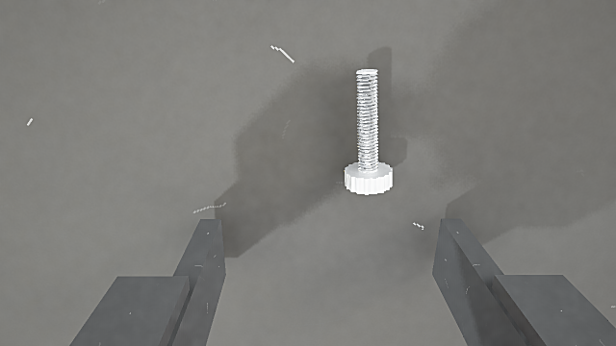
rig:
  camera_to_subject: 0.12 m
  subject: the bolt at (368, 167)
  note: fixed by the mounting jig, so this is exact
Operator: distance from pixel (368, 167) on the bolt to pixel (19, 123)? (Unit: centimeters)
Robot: 11.3
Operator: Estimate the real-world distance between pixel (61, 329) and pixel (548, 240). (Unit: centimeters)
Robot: 19.4
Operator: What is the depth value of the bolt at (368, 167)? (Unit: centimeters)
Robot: 12
